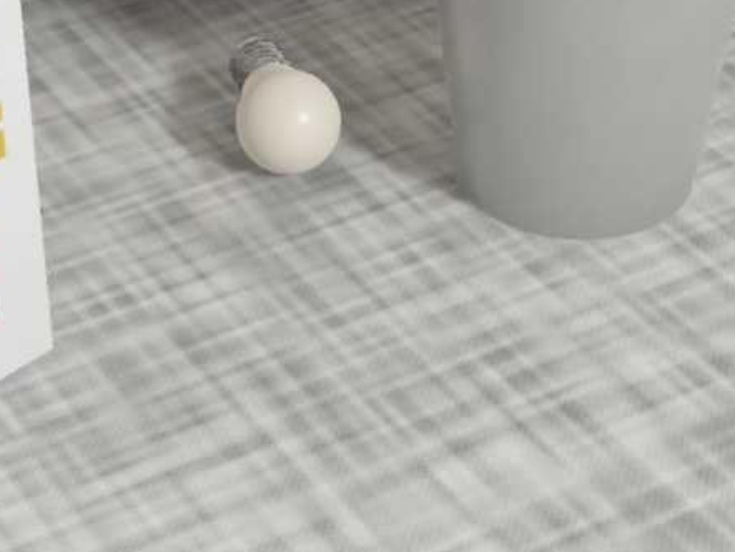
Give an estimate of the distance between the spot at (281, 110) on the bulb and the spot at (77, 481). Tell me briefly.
About 113 mm apart.
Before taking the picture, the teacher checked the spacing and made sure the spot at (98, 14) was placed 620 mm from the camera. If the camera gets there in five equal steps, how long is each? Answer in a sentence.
Going by the figure you gave, it's 124 mm.
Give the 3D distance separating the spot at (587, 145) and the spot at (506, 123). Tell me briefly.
Straight line: 18 mm.
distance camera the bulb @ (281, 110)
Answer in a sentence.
The depth is 543 mm.
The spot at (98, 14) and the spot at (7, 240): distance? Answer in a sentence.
I get 153 mm.
